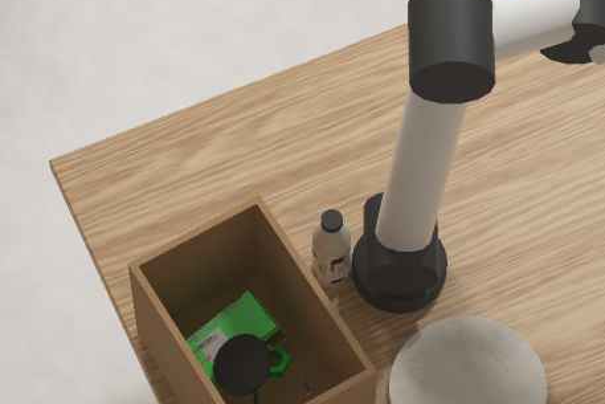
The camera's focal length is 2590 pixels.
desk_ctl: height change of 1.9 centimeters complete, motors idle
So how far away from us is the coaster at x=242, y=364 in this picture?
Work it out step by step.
Actual size ~ 8.4 cm
Edge pixels: (220, 387), (264, 343)
Size in pixels = sqrt((264 - 220)**2 + (387 - 343)**2) = 62 px
Depth = focal length * actual size / size in pixels = 2590 * 8.4 / 62 = 350.9 cm
